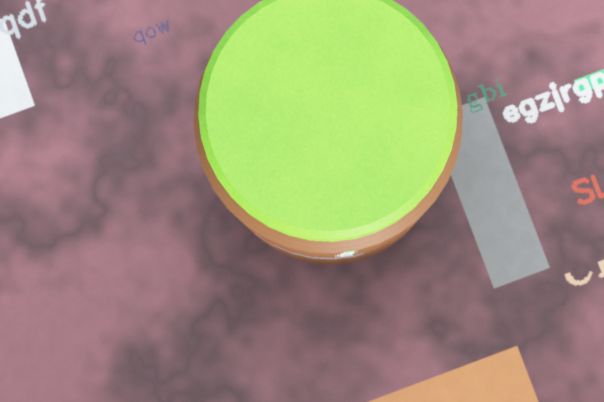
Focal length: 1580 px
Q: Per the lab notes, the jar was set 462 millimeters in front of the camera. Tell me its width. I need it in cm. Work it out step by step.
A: Distance from the camera = 46.2 cm (from the question)
Edge pixels: (229, 29), (427, 209)
Size in the image = √((427 − 229)² + (209 − 29)²) = 268 px
True size = distance from the camera × size in the image / focal length = 46.2 × 268 / 1580 = 7.8 cm
